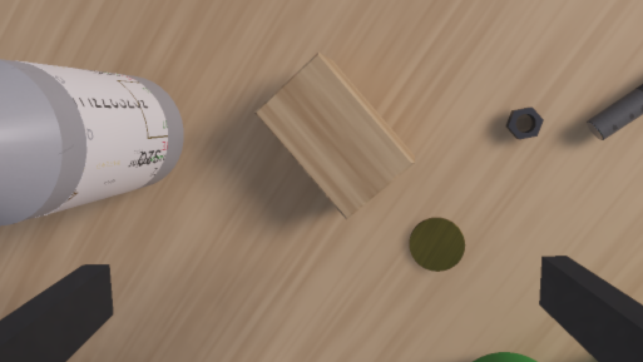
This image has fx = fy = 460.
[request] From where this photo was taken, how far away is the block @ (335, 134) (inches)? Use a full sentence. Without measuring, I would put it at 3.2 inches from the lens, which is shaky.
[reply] The distance between the lens and the block @ (335, 134) is 7.2 inches.
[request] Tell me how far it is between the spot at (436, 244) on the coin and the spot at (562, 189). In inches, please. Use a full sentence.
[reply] Going straight from the spot at (436, 244) on the coin to the spot at (562, 189) covers 2.4 inches.
